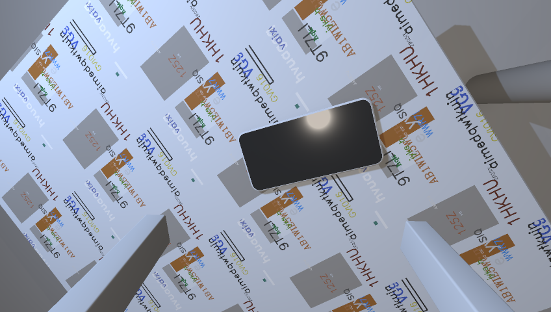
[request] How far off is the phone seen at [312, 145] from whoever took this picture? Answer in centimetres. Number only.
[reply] 26.8
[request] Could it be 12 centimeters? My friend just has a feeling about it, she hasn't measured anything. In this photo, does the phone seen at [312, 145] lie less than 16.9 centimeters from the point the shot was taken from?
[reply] no
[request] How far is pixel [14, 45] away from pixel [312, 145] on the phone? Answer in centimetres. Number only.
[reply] 145.9
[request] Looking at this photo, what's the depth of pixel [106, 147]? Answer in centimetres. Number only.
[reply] 32.5
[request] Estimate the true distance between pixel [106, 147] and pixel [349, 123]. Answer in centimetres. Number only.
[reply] 30.6
